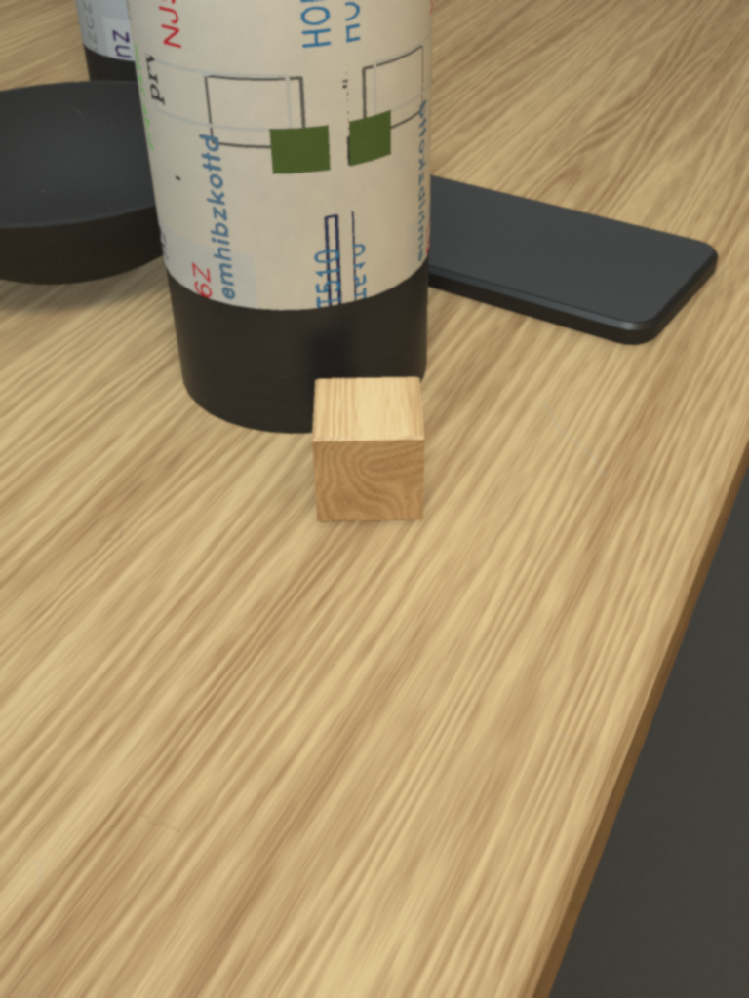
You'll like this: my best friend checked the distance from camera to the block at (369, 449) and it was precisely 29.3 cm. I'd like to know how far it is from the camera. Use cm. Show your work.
Depth = 29.3 cm (given)
No estimate is needed, so the answer is 29.3 cm.
